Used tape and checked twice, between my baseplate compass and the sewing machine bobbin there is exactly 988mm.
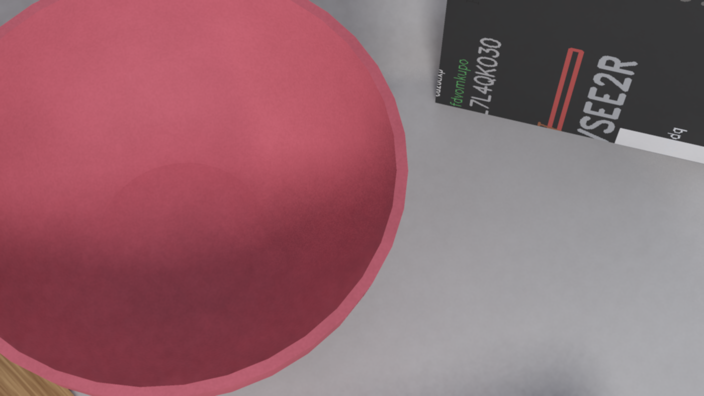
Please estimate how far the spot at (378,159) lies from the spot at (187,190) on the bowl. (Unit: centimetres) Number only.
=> 6.4
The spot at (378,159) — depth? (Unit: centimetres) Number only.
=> 36.3
